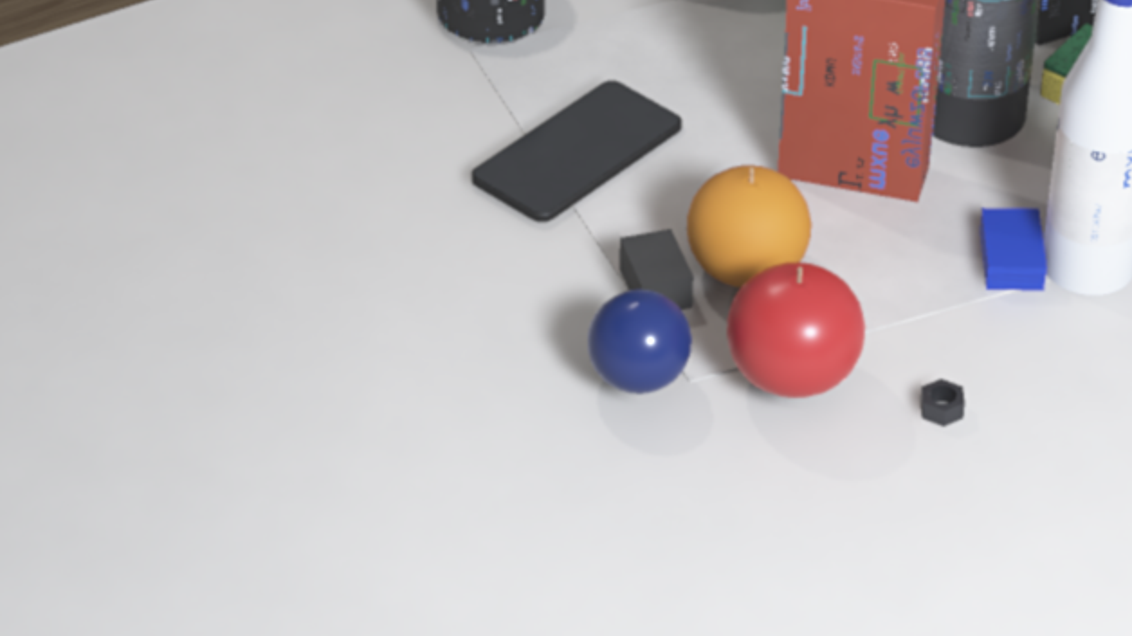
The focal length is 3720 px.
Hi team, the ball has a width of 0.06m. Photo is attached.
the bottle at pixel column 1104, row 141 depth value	2.22m
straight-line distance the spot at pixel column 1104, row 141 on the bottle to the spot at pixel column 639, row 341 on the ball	0.3m
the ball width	0.06m
